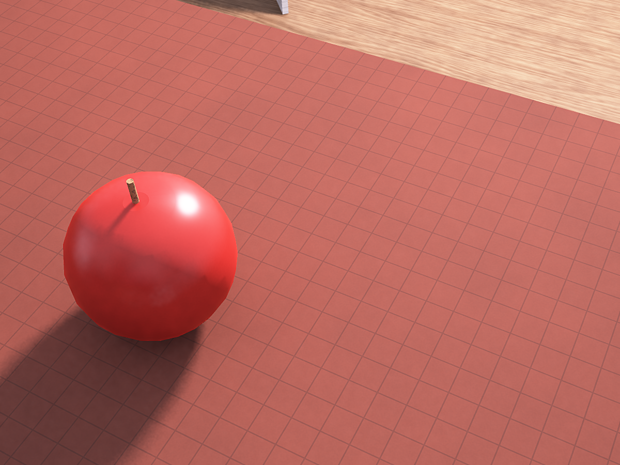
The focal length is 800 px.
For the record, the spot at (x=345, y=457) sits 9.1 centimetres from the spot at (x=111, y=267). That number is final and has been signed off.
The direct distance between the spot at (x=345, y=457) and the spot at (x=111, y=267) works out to 9.1 centimetres.
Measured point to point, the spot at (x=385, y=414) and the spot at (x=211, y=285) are 6.8 centimetres apart.
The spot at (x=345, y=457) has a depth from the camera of 24.3 centimetres.
